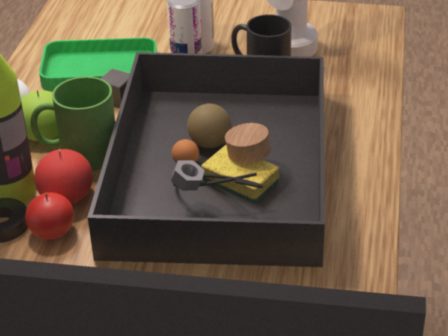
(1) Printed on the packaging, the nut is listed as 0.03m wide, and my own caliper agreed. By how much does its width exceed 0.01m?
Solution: 0.02m
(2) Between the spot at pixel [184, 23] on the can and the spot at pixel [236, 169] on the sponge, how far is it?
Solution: 0.24m
